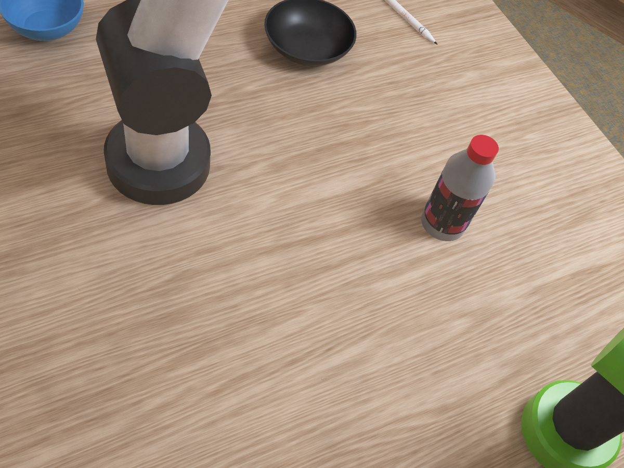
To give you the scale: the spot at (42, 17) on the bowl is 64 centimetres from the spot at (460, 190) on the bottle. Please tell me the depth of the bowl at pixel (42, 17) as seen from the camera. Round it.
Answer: 100 centimetres
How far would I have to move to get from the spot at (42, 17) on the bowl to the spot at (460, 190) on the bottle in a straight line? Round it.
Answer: 64 centimetres
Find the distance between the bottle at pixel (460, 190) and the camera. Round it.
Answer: 81 centimetres
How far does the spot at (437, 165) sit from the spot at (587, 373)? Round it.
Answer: 33 centimetres
